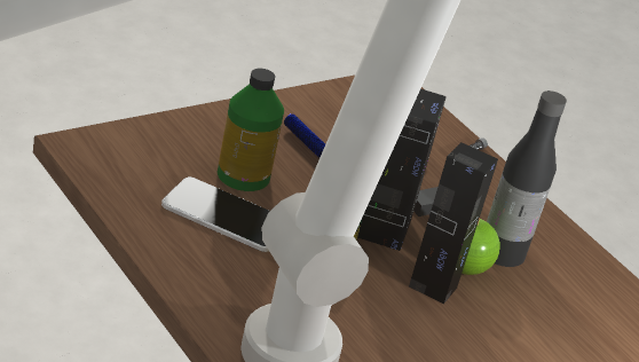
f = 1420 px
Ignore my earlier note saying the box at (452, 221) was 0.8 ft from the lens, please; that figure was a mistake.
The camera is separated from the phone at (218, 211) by 5.7 ft.
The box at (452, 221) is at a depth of 5.3 ft.
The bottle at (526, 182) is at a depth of 5.5 ft.
